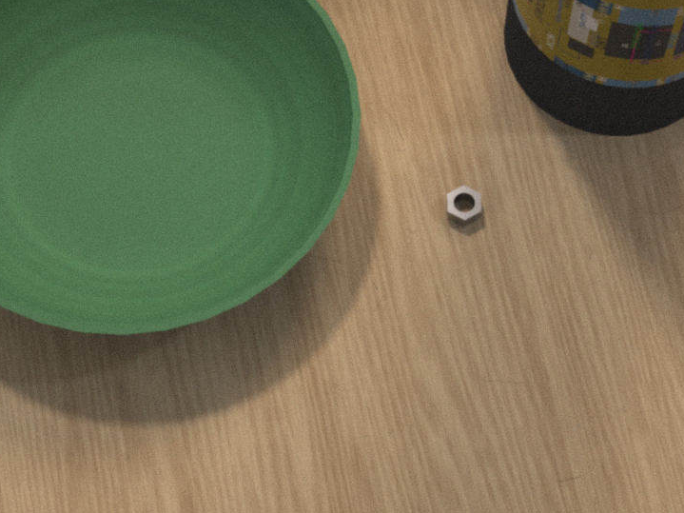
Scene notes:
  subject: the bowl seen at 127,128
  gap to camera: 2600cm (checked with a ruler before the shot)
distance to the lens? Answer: I think there's been a mix-up: it looks like 76.7cm, not 2600cm.
